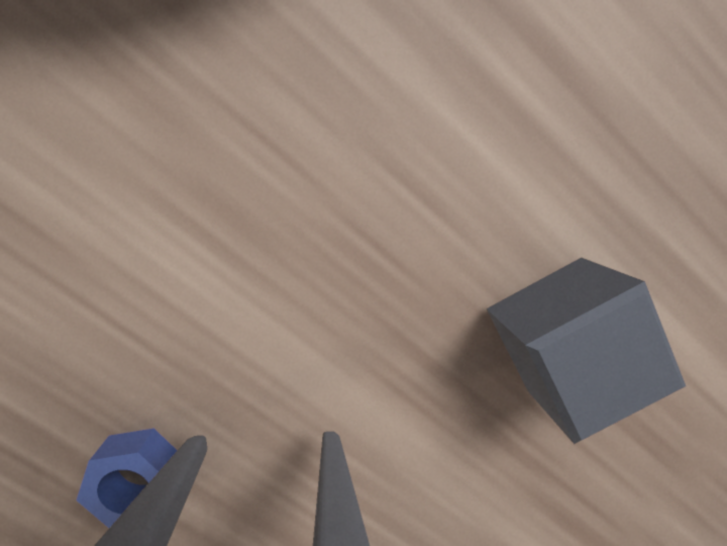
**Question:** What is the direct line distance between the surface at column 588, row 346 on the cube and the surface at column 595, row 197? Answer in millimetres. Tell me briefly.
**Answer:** Around 39 millimetres.

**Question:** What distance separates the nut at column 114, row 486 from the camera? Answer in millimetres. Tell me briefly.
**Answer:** Depth: 113 millimetres.

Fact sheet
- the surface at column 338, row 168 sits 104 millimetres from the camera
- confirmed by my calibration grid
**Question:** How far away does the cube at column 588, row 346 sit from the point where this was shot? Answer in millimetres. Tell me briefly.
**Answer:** 90 millimetres.

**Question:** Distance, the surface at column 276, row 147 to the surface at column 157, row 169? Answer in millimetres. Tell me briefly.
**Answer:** I get 27 millimetres.

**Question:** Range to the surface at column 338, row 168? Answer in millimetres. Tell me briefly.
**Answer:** Based on your figure, 104 millimetres.

